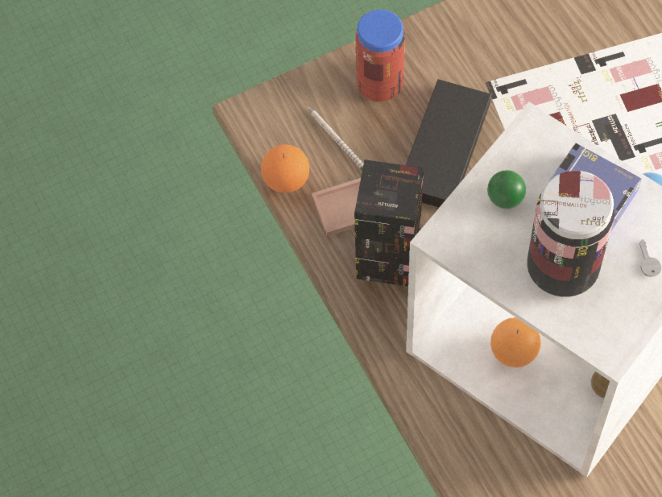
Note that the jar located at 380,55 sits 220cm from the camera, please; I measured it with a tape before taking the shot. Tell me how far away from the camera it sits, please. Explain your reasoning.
Depth ≈ 220.0 cm (your figure)
Answer: 220.0 cm
